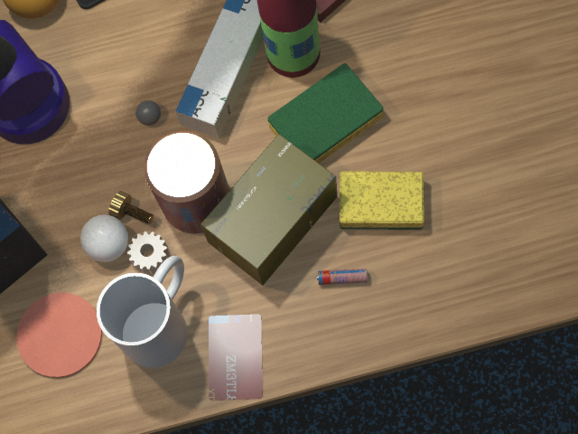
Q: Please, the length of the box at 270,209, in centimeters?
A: 13cm
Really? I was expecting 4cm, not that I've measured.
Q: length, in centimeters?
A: 13cm
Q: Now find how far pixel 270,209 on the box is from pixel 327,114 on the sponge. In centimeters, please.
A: 14cm
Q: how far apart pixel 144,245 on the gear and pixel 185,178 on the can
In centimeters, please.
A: 12cm
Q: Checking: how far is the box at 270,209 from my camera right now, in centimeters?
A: 113cm
